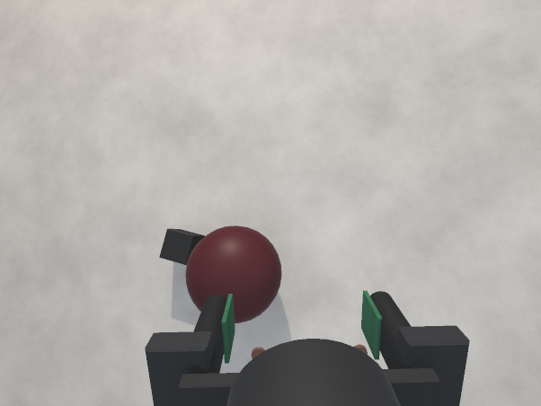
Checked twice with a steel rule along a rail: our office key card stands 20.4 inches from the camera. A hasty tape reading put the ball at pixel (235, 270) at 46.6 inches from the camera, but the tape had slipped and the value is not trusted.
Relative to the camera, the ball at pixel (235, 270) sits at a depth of 7.1 inches.
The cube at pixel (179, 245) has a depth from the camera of 9.2 inches.
